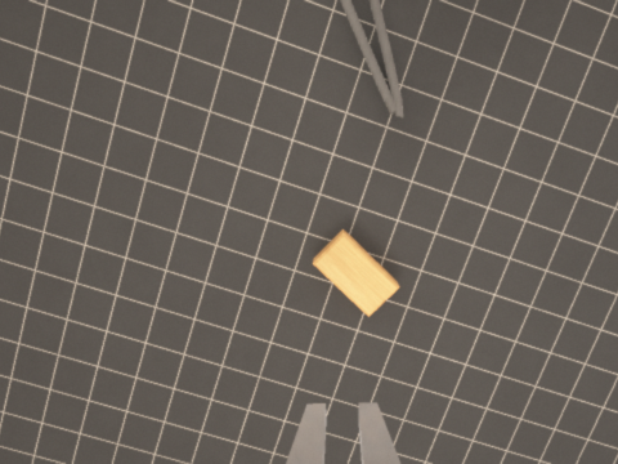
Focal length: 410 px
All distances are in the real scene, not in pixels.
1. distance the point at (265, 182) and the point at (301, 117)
4.4 cm
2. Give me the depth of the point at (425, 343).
26.4 cm
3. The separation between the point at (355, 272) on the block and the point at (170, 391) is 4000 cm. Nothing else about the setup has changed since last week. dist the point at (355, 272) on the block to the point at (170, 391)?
It looks closer to 14.8 cm, so I'd double-check that 4000 cm.
